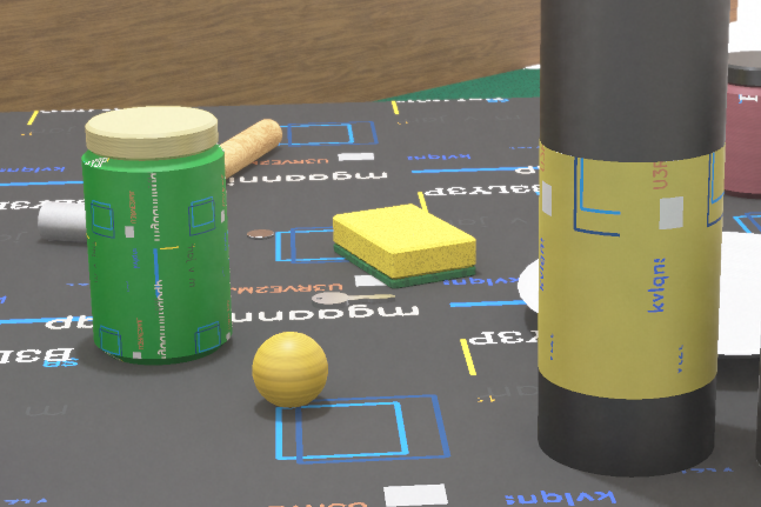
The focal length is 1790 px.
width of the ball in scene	3.8 centimetres
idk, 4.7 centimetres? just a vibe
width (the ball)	3.8 centimetres
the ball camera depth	92.3 centimetres
